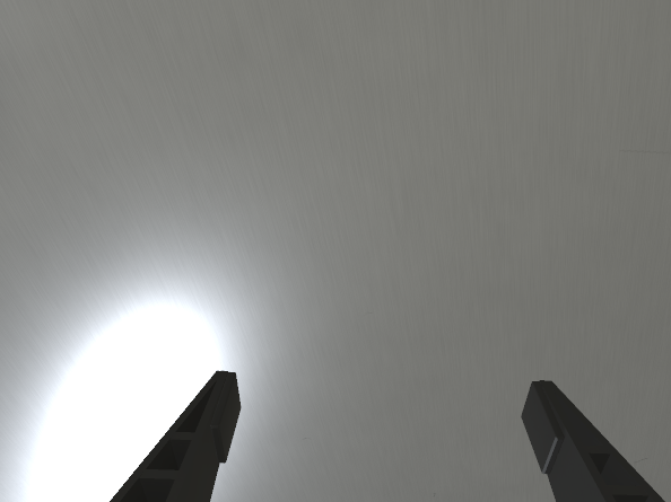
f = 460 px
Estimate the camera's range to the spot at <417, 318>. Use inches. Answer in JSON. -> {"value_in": 10.4}
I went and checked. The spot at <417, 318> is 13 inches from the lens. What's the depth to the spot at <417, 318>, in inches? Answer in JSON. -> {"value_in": 13}
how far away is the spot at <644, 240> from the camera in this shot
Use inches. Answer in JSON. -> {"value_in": 11.6}
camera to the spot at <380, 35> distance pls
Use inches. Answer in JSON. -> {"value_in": 9.6}
